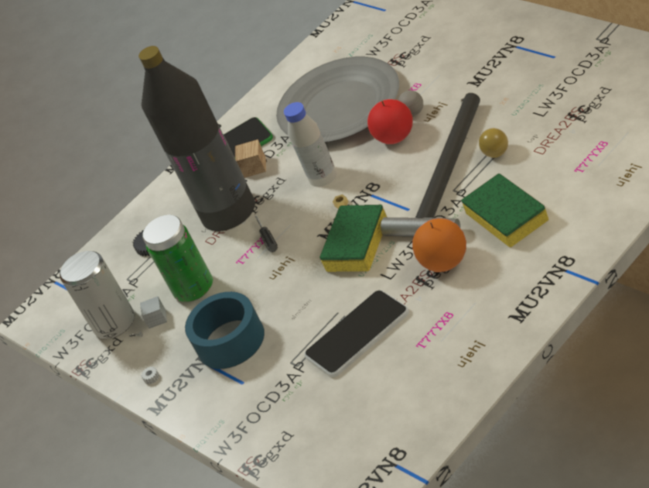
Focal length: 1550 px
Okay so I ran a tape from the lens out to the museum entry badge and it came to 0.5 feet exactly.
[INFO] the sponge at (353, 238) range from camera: 7.1 feet
